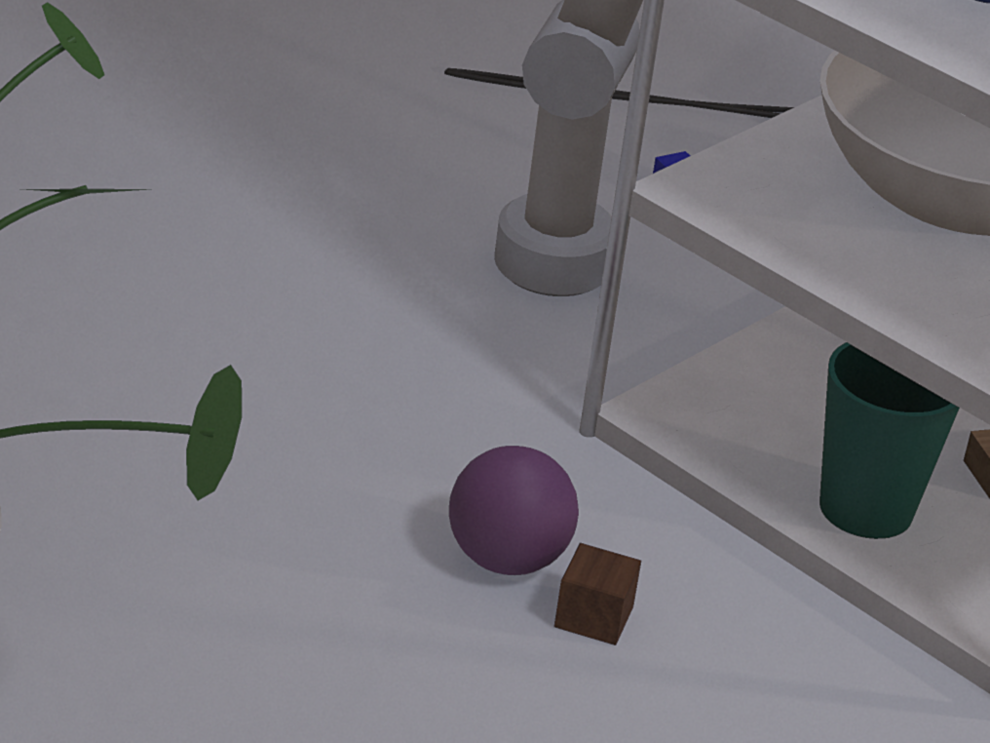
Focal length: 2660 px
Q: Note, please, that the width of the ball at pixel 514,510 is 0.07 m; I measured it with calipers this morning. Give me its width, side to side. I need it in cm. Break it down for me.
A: Physical size = 7.0 cm (from the question)
So the width is 7.0 cm.
